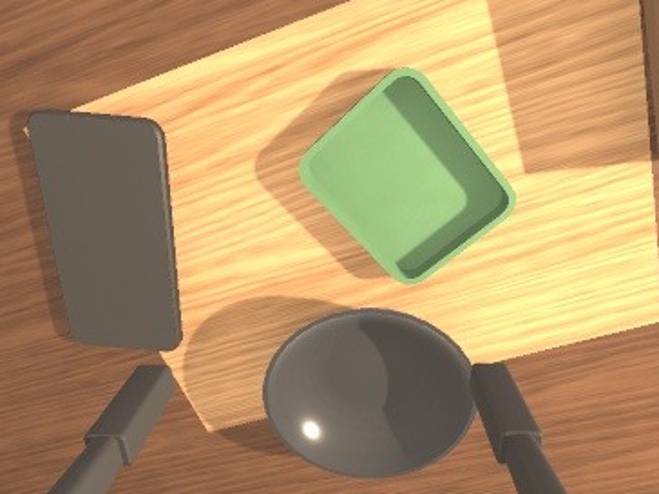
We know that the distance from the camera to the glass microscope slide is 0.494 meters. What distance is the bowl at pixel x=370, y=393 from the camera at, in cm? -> It's 29.5 cm away.
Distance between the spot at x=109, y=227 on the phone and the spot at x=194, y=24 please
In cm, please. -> roughly 12.5 cm
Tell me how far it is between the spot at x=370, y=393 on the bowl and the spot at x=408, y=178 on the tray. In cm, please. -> 15.5 cm
